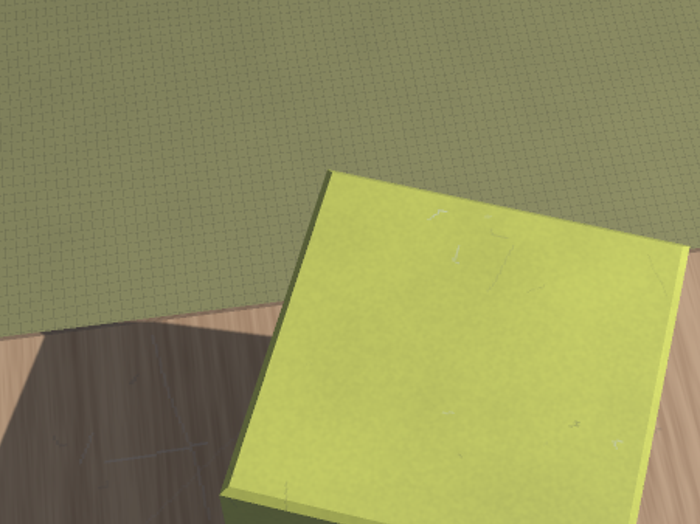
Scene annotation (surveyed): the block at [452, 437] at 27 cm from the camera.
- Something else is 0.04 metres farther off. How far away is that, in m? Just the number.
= 0.31
